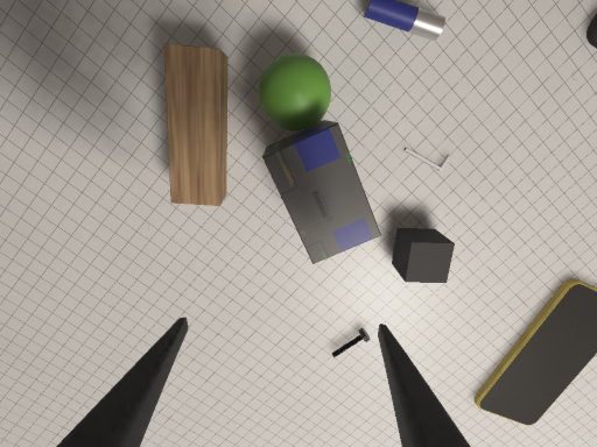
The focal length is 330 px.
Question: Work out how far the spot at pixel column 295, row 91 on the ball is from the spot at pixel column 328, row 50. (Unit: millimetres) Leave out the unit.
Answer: 59

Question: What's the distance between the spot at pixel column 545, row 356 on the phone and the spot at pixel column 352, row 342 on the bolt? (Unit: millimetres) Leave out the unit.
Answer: 181

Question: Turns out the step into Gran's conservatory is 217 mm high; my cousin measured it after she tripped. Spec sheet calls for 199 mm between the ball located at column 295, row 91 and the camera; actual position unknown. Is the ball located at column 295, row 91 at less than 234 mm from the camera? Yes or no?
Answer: Yes.

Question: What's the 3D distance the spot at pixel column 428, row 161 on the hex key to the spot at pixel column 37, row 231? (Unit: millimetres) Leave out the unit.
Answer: 299

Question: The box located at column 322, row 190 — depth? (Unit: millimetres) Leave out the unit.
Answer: 191

